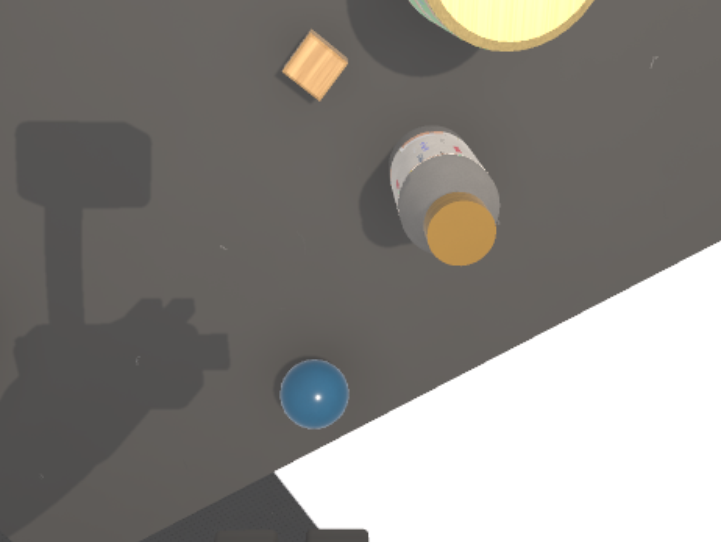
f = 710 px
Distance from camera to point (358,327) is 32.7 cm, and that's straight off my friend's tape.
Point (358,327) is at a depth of 32.7 cm.
